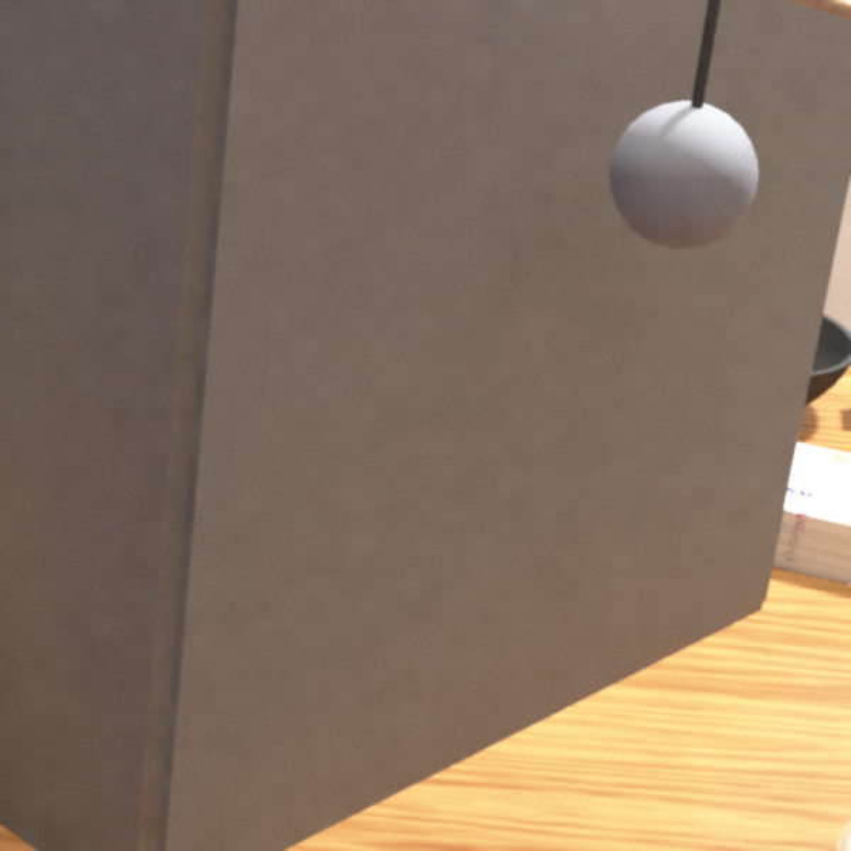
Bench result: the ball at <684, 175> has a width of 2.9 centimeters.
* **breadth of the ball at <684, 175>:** 2.9 centimeters
